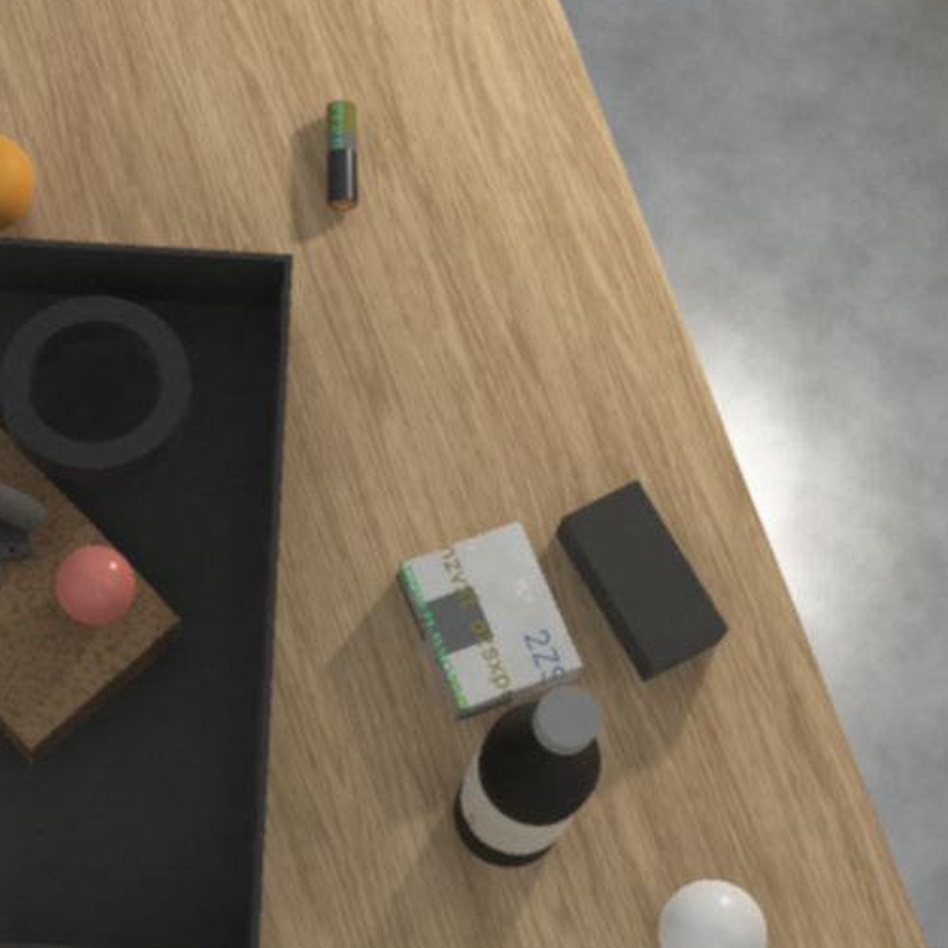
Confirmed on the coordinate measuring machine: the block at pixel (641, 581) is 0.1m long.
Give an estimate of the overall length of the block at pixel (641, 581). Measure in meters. 0.1m
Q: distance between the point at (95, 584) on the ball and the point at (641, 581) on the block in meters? 0.3m
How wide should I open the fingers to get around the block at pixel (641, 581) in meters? 0.06m
